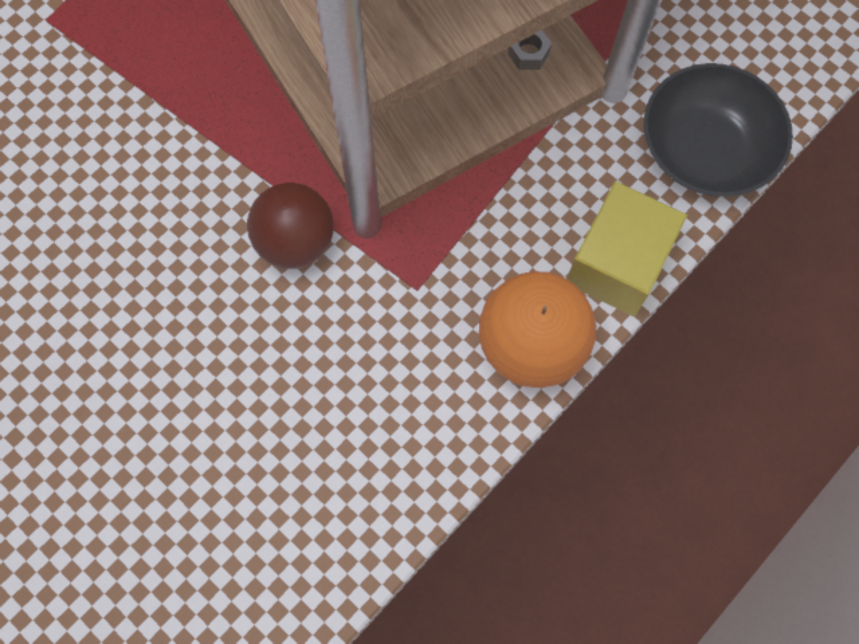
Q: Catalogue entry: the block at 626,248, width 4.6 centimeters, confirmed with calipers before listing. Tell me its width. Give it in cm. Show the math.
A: Actual size = 4.6 cm (your figure)
There's nothing to calculate: the width is 4.6 cm.
